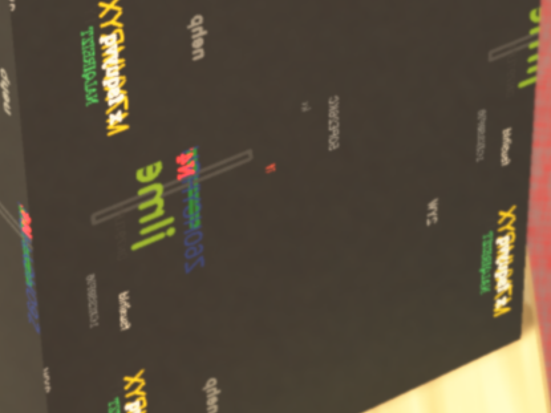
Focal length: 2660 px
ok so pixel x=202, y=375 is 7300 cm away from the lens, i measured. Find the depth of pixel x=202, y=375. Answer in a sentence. I think there's been a mix-up: it looks like 43 cm, not 7300 cm.
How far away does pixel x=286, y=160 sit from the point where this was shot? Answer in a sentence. It's roughly 41 cm from the lens.
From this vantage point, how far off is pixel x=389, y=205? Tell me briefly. About 43 cm from the camera.
